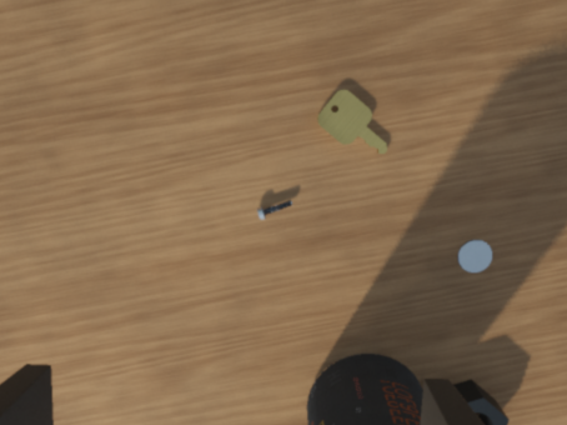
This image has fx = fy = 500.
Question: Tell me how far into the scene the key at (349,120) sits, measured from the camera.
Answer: Maybe 27.3cm.

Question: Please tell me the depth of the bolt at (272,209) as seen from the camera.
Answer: I'd say 28.3cm.

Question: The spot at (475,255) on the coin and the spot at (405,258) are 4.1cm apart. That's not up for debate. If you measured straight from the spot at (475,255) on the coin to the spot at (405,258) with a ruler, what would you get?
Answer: You said it's 4.1cm.

